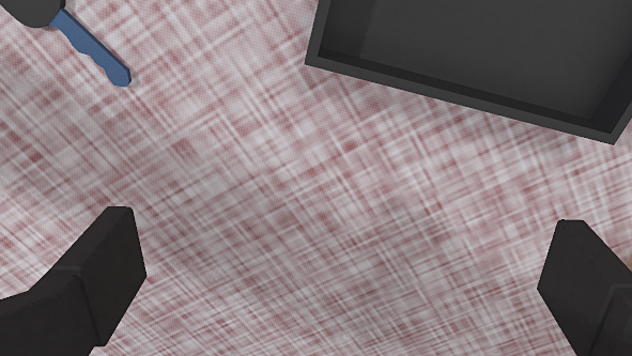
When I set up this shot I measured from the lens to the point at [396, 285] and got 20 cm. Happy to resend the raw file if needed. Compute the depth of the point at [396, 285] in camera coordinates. Using the given value, 20 cm.
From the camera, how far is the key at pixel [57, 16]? It's 14.4 cm away.
